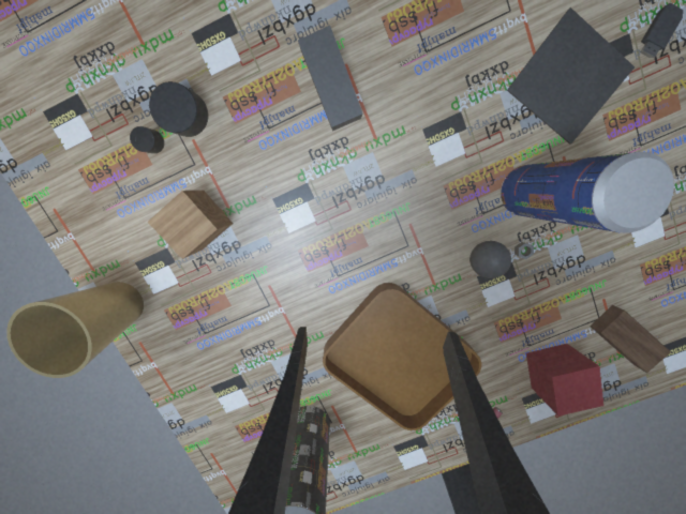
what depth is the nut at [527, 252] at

34.8 centimetres

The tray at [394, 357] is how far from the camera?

37.6 centimetres

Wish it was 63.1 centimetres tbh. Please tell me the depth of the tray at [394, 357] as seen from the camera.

37.6 centimetres

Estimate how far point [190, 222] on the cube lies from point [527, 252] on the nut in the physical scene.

35.2 centimetres

